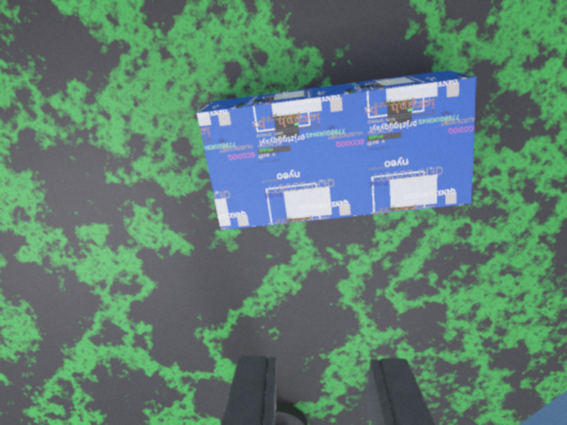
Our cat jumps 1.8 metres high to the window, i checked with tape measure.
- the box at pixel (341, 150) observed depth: 0.39 metres
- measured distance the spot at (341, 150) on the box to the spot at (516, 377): 0.42 metres
